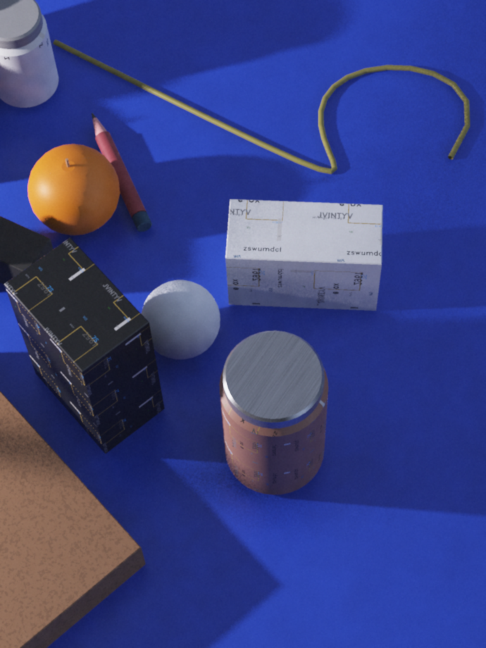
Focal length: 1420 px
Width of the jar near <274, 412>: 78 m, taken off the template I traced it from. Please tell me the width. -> I think there's been a mix-up: it looks like 78 millimeters, not 78 m.
